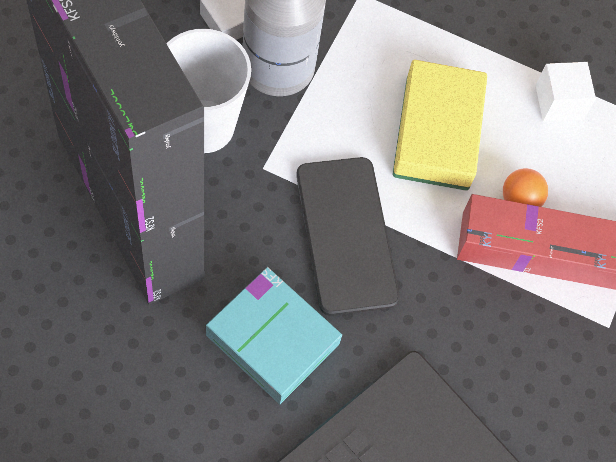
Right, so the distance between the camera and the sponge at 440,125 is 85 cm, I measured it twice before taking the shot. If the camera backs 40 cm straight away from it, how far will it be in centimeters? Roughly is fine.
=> 125 cm
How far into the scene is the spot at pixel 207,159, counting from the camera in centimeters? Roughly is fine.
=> 85 cm
